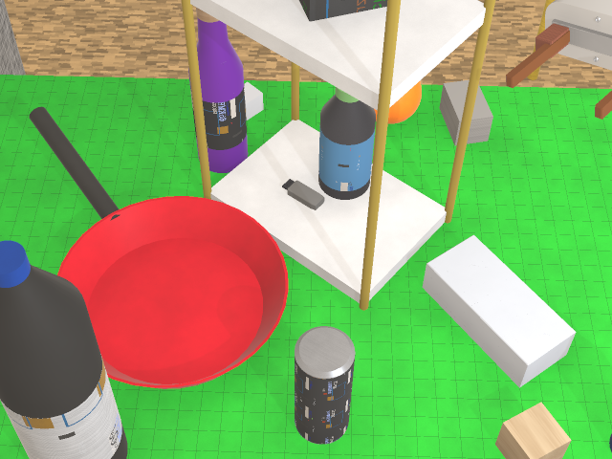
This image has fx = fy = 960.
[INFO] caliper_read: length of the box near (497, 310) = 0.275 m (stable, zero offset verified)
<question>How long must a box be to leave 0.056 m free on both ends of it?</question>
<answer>It works out to 0.387 m.</answer>
